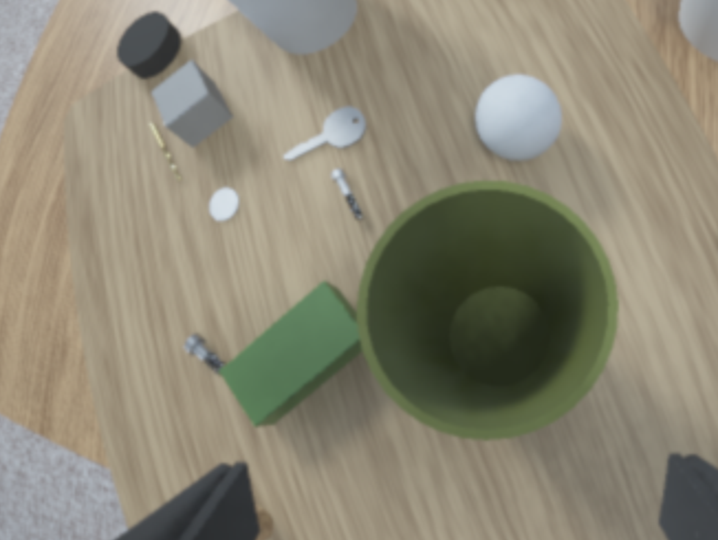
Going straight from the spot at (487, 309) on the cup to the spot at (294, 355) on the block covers 96 mm.
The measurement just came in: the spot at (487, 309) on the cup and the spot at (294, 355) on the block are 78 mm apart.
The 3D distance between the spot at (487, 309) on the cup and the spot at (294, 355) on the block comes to 78 mm.
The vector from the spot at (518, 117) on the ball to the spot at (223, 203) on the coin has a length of 141 mm.
